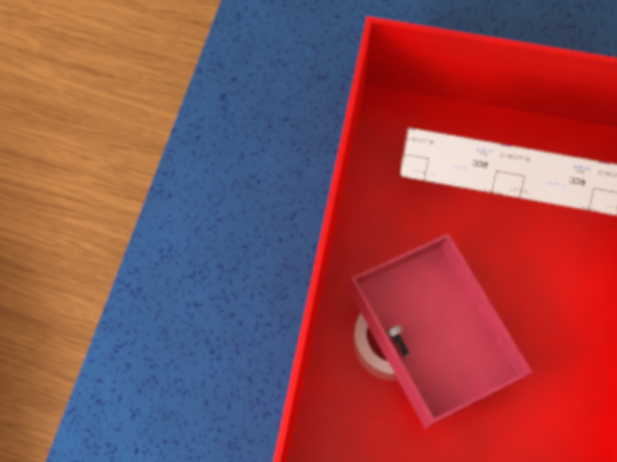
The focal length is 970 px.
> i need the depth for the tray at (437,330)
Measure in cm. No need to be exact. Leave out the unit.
123
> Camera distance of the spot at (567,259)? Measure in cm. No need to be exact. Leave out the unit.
131
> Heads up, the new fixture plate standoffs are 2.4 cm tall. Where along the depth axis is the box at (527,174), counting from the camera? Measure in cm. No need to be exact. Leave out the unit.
113
